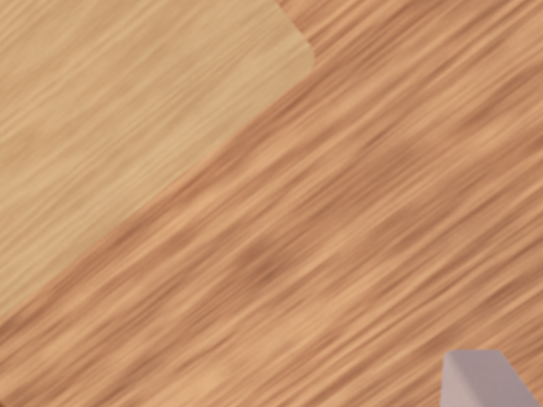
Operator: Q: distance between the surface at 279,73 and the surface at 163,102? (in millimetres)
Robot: 52 mm
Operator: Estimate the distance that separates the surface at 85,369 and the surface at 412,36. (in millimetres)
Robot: 218 mm
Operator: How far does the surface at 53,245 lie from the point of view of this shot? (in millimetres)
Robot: 364 mm
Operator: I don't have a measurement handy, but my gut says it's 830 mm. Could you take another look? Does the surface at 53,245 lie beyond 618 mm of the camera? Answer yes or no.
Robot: no
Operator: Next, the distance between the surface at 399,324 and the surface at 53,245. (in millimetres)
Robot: 167 mm
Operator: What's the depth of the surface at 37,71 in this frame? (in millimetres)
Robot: 337 mm
